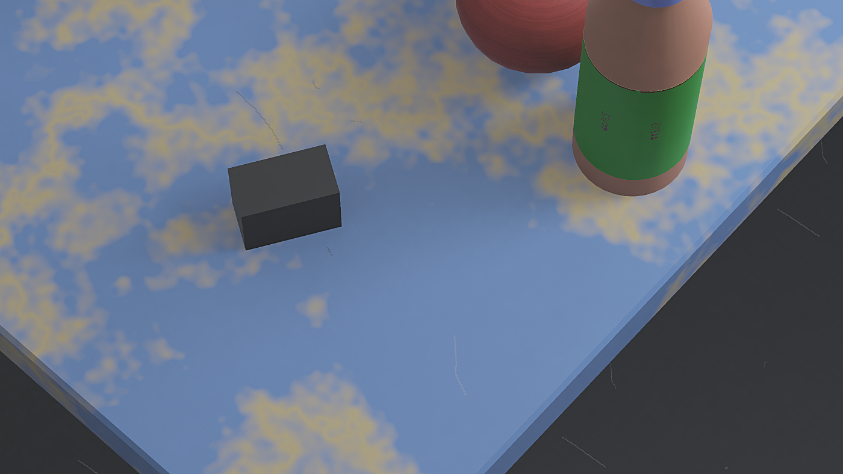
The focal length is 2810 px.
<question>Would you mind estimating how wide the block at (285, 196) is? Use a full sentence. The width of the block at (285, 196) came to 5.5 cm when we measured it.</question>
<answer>Measured across, the block at (285, 196) comes to 5.5 cm.</answer>
